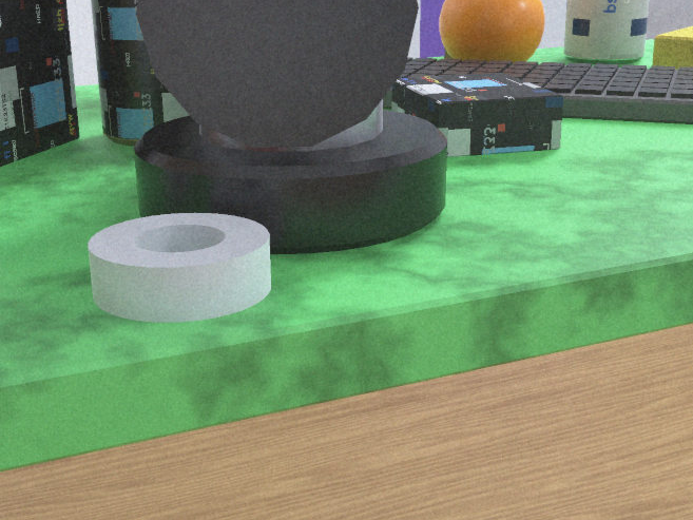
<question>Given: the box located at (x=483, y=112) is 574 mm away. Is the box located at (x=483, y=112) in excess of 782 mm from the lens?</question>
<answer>No.</answer>
